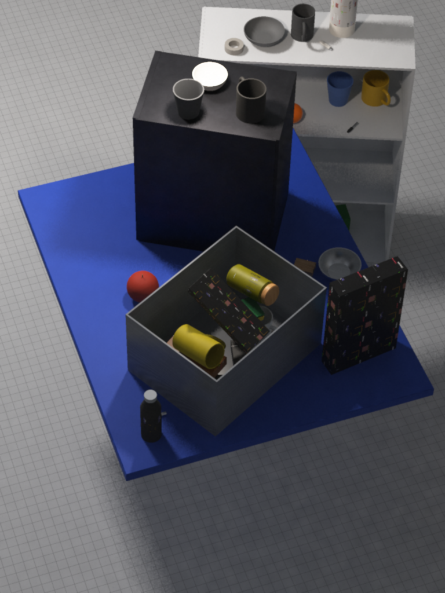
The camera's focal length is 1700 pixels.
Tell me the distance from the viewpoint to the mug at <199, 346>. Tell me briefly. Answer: It's 13.4 feet away.
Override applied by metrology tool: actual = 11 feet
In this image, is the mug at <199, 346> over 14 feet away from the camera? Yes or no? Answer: no
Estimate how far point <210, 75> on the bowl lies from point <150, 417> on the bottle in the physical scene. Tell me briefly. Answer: 2.4 feet
